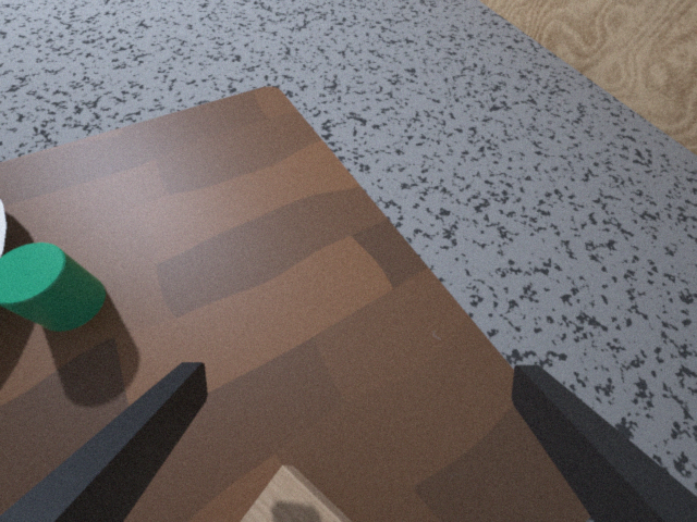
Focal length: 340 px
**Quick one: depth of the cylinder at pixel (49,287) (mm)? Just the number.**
170

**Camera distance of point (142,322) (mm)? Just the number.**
201

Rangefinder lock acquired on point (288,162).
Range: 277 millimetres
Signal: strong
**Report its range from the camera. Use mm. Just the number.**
277

